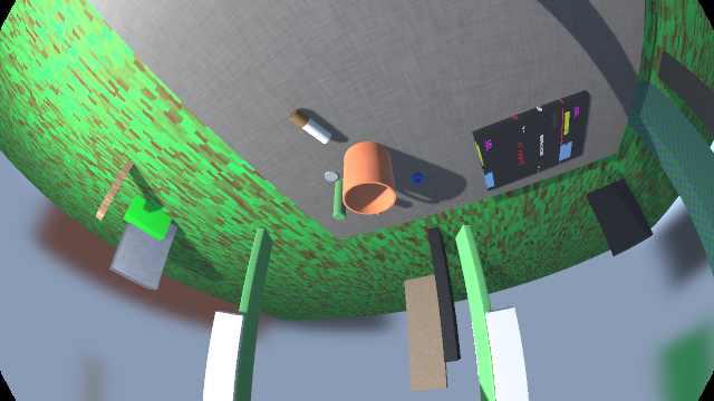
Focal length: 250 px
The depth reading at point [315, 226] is 183.2 cm.
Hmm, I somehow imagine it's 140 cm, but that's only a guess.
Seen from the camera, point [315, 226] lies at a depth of 183.2 cm.
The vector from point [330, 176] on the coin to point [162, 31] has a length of 36.4 cm.
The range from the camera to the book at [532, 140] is 34 cm.
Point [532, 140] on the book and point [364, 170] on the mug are 29.9 cm apart.
